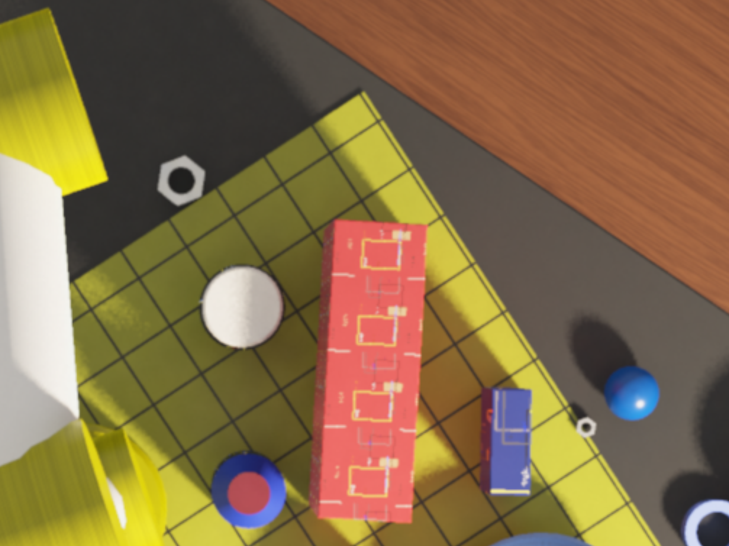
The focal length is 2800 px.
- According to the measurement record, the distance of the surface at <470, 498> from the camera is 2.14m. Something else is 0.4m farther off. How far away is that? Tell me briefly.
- That would be 2.54m.
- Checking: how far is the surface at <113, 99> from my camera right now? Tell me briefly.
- The camera is 2.14m from the surface at <113, 99>.
